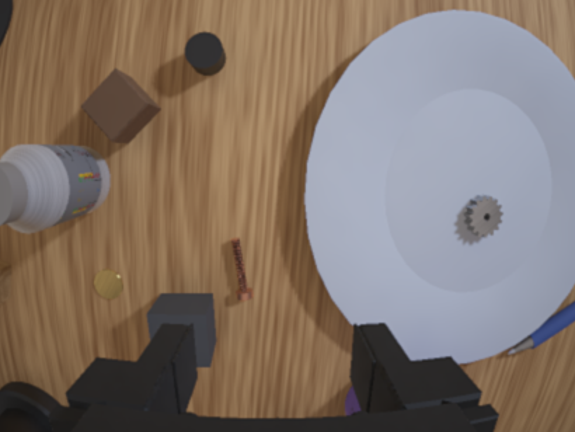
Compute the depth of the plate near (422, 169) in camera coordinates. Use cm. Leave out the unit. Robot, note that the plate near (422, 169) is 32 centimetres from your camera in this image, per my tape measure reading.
32

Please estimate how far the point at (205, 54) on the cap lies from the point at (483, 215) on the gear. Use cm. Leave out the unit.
27.6

